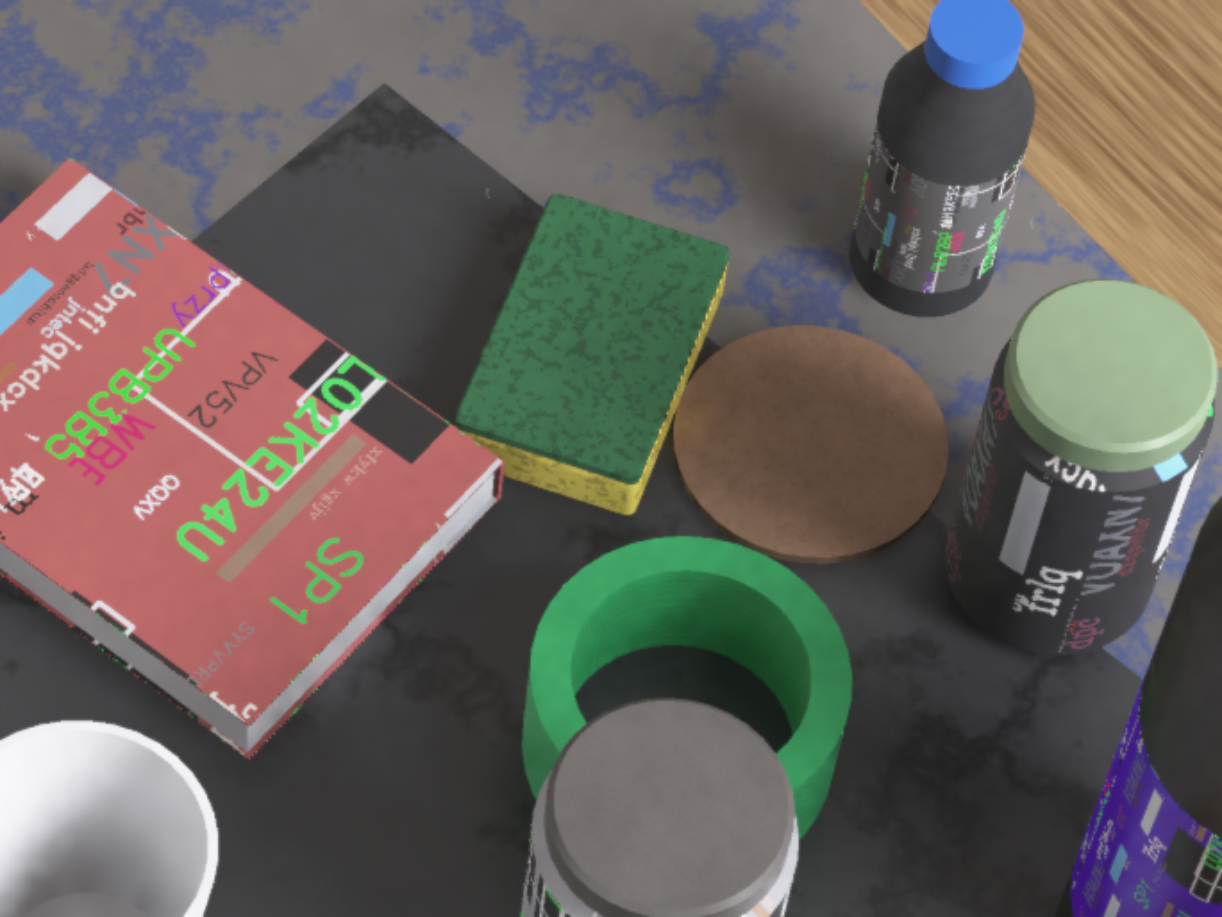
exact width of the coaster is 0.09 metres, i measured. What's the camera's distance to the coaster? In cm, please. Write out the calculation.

Real span = 9.0 cm (your figure)
Endpoints: (674, 444), (947, 444)
Span in pixels = 947 − 674 = 273 px
Focal length ≈ 4190 px
Depth = focal length × real span / span in pixels = 4190 × 9.0 / 273 = 138.1 cm
